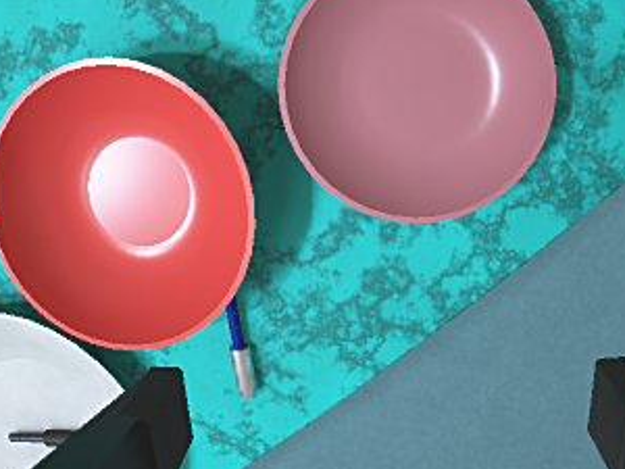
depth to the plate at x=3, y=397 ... 384mm.
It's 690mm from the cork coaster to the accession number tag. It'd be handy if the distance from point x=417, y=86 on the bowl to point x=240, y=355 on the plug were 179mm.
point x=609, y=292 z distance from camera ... 994mm.
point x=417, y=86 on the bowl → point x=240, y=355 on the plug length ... 167mm.
